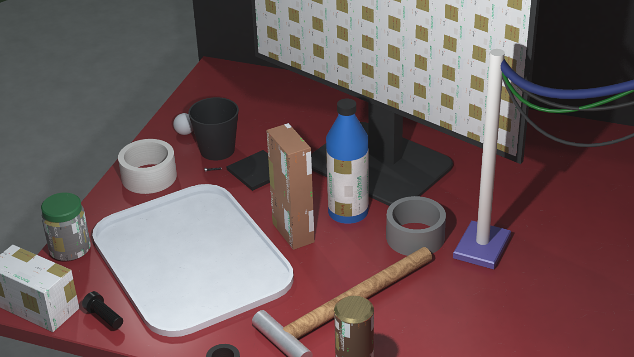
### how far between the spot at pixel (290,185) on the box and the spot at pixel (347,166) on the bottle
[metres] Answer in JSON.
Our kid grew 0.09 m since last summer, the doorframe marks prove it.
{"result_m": 0.11}

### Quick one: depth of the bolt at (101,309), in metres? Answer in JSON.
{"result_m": 1.67}

